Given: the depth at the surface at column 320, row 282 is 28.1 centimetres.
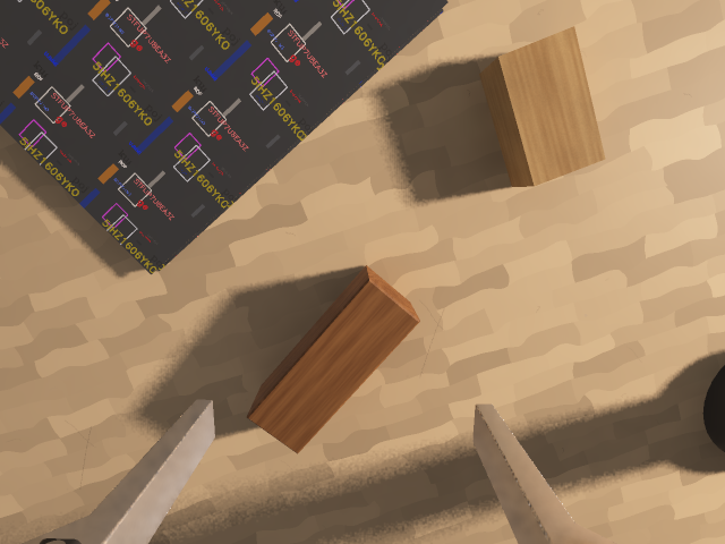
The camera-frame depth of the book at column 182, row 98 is 24.1 centimetres.
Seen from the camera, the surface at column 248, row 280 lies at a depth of 27.9 centimetres.
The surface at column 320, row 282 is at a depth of 28.1 centimetres.
